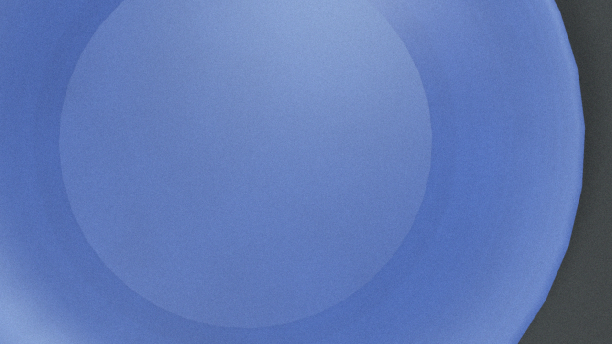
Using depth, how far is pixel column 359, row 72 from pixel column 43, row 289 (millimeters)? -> ~118 mm.
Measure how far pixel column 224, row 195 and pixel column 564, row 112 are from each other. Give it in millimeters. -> ~107 mm.
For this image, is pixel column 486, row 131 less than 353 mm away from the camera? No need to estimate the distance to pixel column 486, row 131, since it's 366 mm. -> No.
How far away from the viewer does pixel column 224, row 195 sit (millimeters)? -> ~372 mm.
